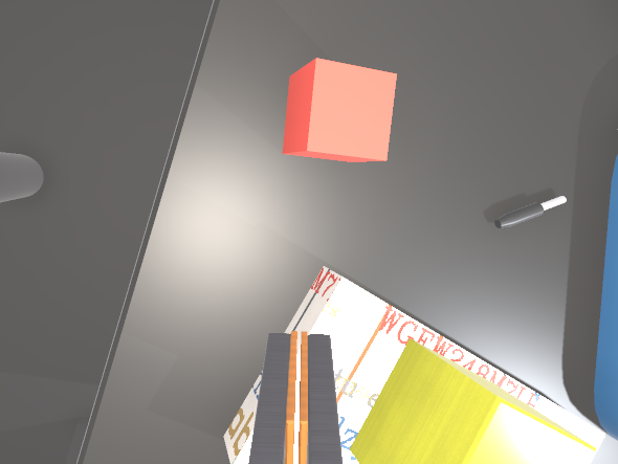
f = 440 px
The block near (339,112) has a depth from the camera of 159 millimetres.
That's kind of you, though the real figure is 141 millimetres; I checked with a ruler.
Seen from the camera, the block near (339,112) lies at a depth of 141 millimetres.
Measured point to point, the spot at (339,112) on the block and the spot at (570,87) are 134 millimetres apart.
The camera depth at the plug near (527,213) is 201 millimetres.
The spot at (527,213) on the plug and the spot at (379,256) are 73 millimetres apart.
